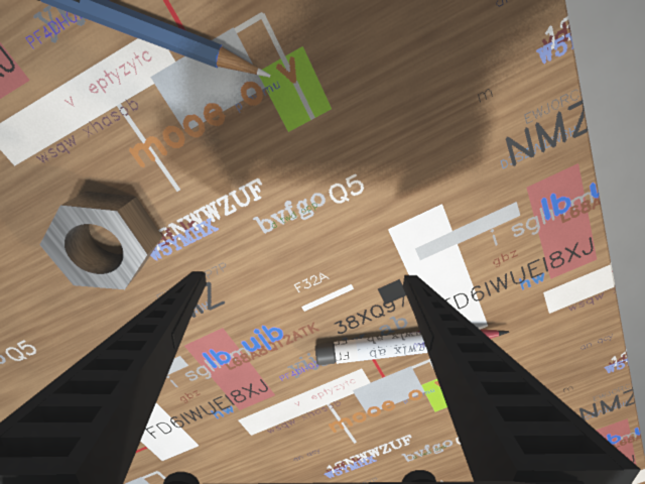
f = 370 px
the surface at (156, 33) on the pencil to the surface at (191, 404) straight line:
20.2 centimeters
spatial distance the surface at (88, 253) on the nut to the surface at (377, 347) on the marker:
15.4 centimeters
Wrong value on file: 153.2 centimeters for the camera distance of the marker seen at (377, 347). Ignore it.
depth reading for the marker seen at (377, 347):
20.4 centimeters
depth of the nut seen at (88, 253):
17.2 centimeters
